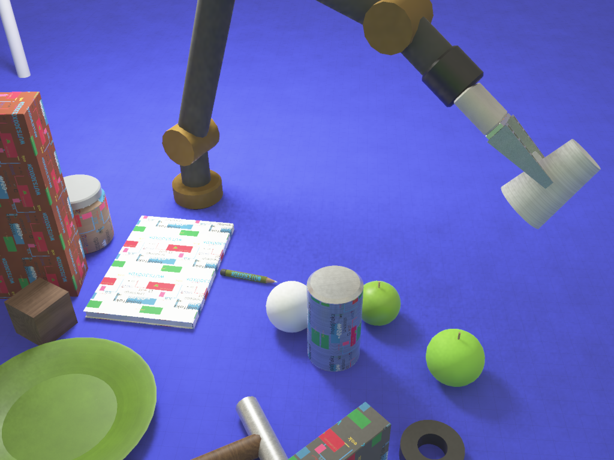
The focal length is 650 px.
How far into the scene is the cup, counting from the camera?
About 744 millimetres from the camera.
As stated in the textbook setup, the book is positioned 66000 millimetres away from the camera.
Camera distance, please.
About 935 millimetres, going by the photo. Is 66000 millimetres a typo?
